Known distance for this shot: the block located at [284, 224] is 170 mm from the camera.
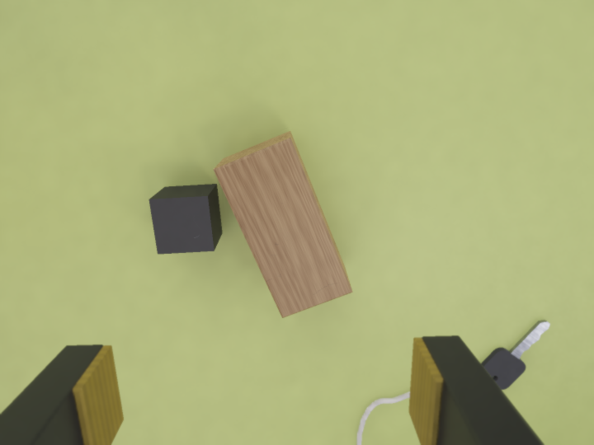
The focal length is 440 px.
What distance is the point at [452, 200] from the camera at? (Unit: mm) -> 198 mm.
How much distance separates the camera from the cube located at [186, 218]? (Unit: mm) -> Depth: 174 mm.
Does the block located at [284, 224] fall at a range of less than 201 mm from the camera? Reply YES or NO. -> YES.
